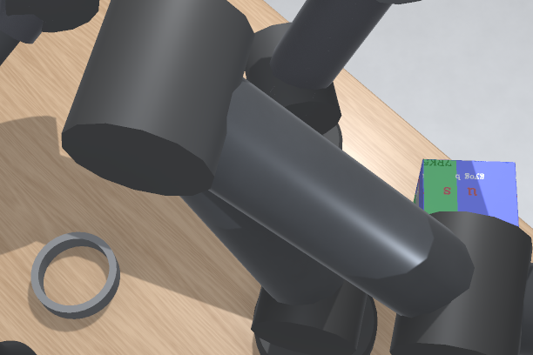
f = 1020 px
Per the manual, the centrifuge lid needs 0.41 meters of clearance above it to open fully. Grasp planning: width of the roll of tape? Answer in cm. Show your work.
Depth: about 110.1 cm
Endpoints: (36, 295), (114, 256)
Size in pixels = sqrt((114 - 36)^2 + (295 - 256)^2) = 87 px
Actual size = depth * size in pixels / focal length = 110.1 * 87 / 1020 = 9.4 cm
